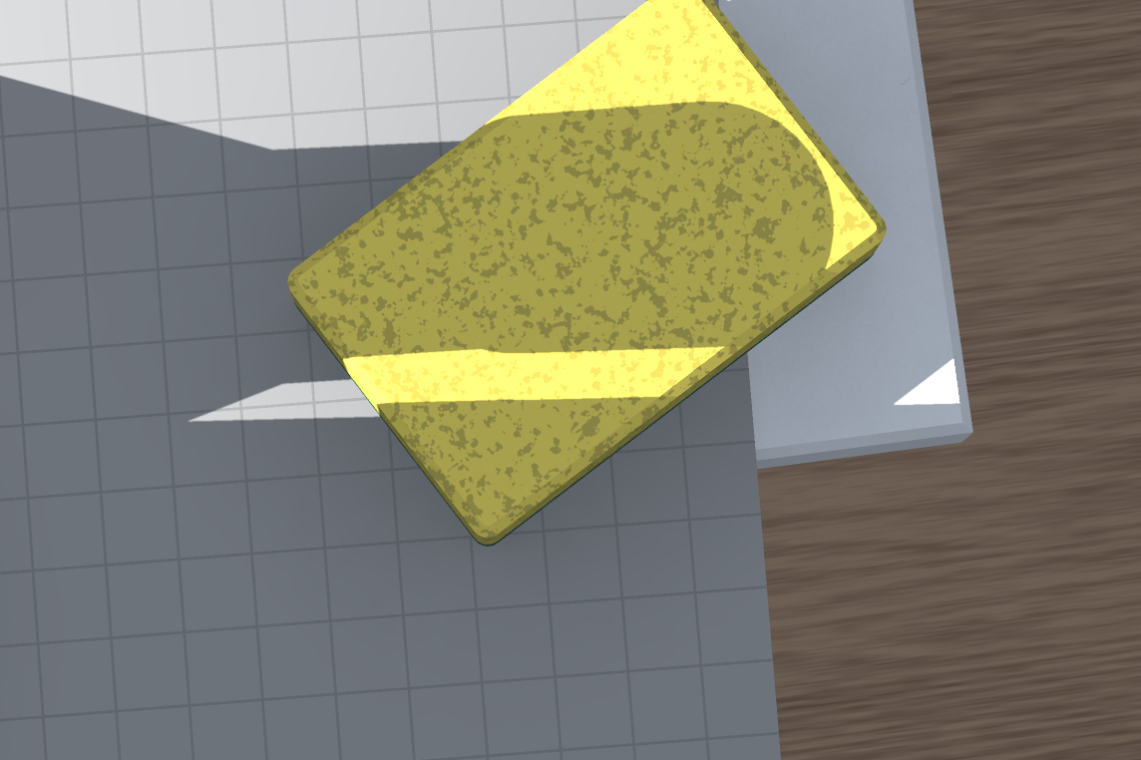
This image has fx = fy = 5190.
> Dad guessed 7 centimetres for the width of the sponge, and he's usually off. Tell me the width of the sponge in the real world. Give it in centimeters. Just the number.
6.4
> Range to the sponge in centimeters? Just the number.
97.5
